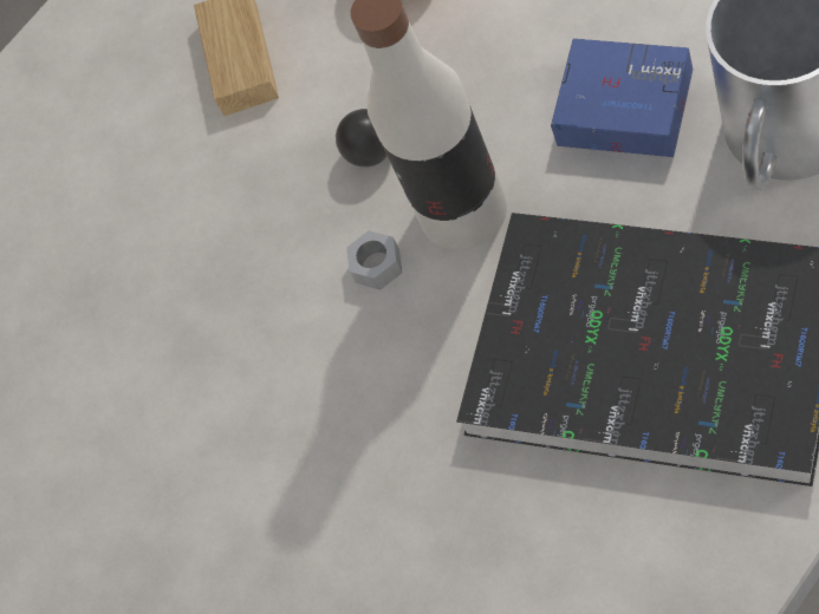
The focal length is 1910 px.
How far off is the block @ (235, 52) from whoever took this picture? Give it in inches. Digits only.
53.3
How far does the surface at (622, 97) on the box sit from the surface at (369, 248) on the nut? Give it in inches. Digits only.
7.7
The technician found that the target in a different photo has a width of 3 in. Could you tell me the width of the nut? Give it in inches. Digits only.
1.4
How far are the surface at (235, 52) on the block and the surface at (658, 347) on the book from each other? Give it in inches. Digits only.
15.4
